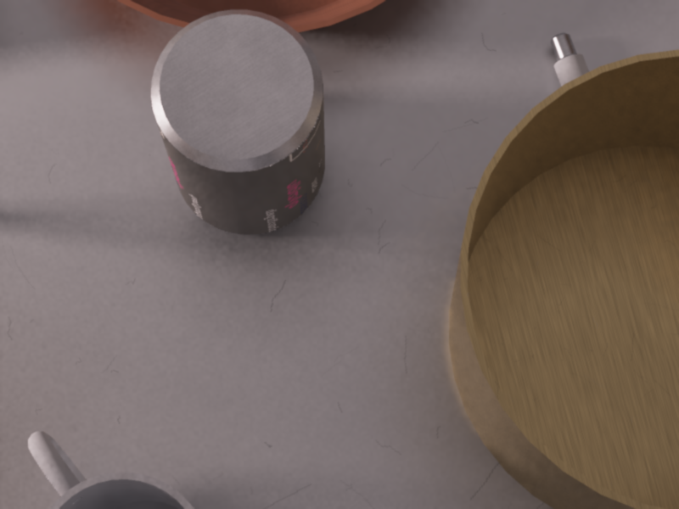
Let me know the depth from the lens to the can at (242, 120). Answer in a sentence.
I'd say 680 mm.
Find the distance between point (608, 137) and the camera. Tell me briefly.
Maybe 772 mm.
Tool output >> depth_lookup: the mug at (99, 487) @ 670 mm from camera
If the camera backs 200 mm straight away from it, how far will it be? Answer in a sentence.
It works out to 870 mm.
